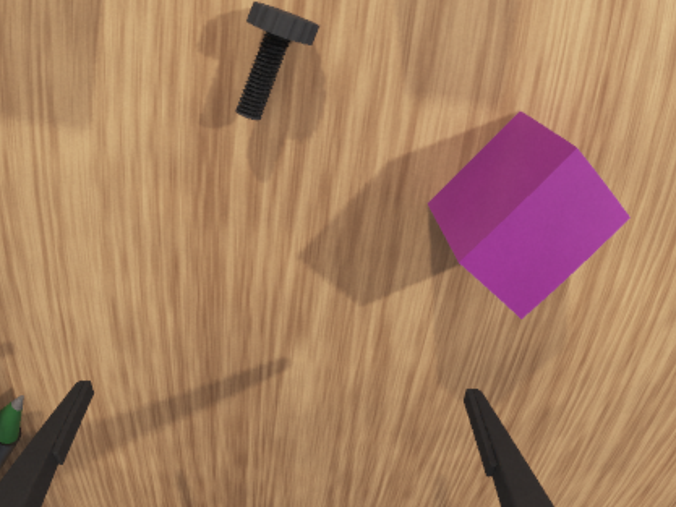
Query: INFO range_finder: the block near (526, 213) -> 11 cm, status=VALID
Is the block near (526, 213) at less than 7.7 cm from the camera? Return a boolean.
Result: False
